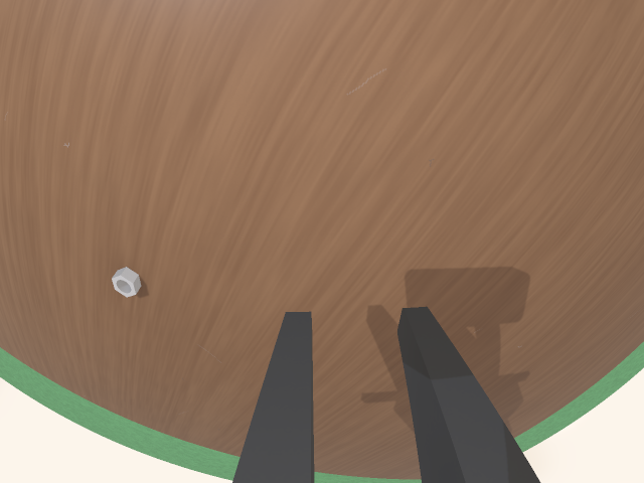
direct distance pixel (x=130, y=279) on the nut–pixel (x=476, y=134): 201 mm
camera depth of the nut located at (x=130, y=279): 168 mm
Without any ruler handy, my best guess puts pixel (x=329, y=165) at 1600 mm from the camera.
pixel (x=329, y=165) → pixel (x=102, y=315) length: 201 mm
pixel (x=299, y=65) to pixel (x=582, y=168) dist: 154 mm
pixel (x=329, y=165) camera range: 138 mm
